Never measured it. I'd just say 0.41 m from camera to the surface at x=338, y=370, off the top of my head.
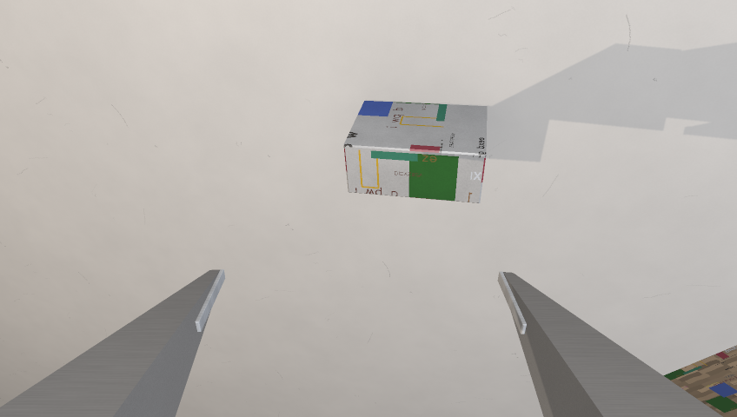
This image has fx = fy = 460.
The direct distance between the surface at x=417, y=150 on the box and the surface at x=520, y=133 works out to 0.08 m.
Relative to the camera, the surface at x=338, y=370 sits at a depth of 0.493 m.
